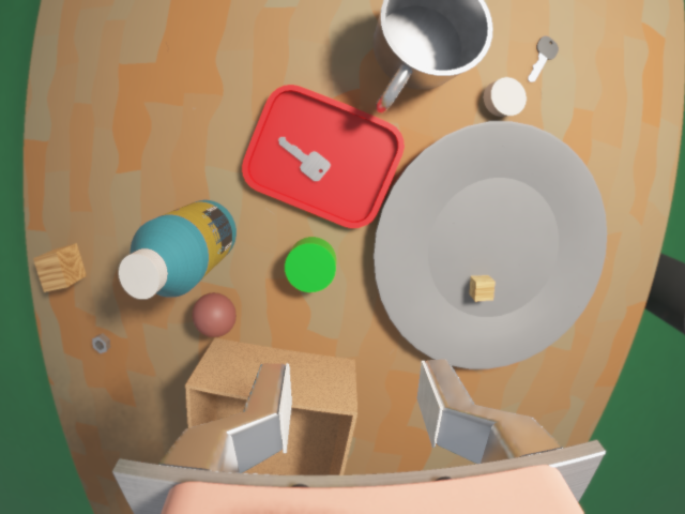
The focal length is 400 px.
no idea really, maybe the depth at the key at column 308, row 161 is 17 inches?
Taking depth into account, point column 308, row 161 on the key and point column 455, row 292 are 7.3 inches apart.
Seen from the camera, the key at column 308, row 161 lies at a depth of 13.3 inches.
